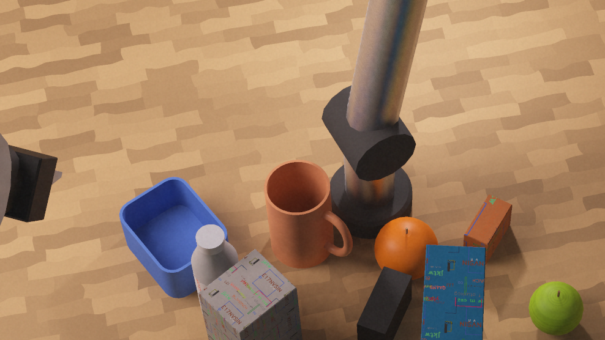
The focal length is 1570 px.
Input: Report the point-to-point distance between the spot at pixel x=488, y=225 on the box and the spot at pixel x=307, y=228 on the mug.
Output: 0.21 m
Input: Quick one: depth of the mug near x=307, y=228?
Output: 1.72 m
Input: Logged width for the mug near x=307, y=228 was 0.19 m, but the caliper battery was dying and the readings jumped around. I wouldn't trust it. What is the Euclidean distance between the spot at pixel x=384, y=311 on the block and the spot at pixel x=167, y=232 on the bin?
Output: 0.29 m
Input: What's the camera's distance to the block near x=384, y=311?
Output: 1.7 m
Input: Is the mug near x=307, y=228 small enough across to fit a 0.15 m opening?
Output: yes
